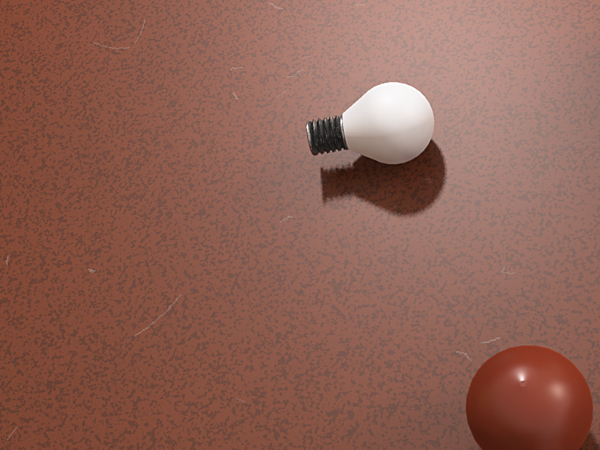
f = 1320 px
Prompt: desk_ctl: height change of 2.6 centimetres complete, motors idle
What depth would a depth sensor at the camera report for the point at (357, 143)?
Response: 48.7 centimetres

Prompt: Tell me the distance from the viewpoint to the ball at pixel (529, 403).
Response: 40.1 centimetres

